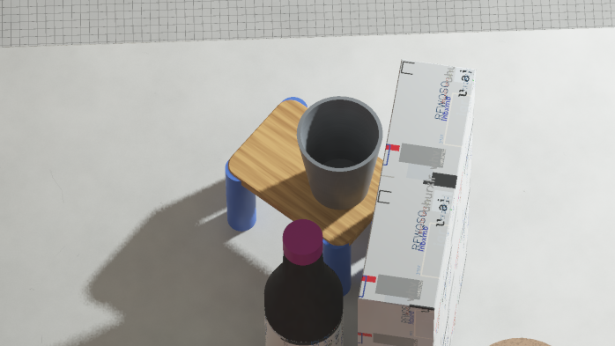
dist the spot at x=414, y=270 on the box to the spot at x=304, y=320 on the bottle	0.2 m
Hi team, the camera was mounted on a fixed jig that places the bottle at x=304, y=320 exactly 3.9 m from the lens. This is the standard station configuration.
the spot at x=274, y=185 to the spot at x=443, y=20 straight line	1.1 m
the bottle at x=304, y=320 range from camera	3.9 m
